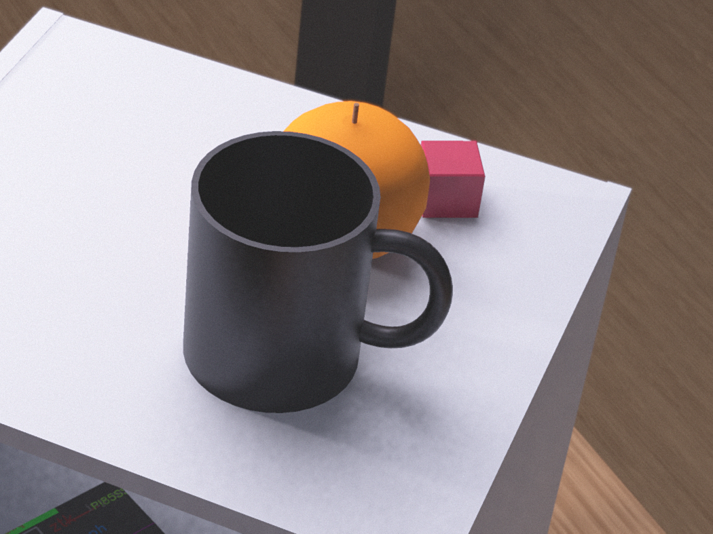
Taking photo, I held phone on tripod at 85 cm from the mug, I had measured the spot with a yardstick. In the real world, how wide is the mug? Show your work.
Depth ~ 85.0 cm, as given
Endpoints: (186, 267), (451, 281)
Size in pixels = sqrt((451 - 186)**2 + (281 - 267)**2) = 265 px
Focal length ~ 1990 px
Physical size = depth * size in pixels / focal length = 85.0 * 265 / 1990 = 11.3 cm
